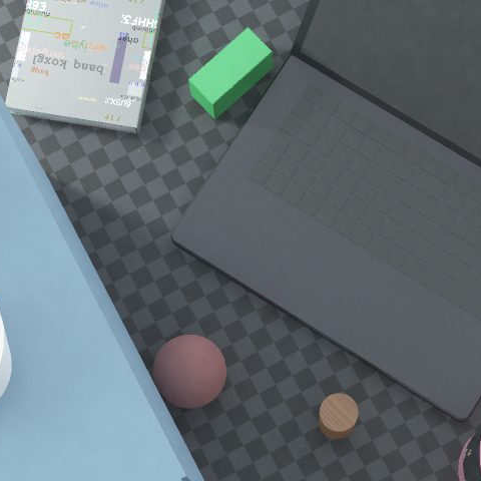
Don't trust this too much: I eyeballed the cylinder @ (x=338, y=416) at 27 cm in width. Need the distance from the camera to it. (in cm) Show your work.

True span ≈ 3.4 cm
Edge pixels: (319, 415), (357, 415)
Span in pixels = 357 − 319 = 38 px
Focal length ≈ 1510 px
Distance from the camera = focal length × true span / span in pixels = 1510 × 3.4 / 38 = 135.1 cm
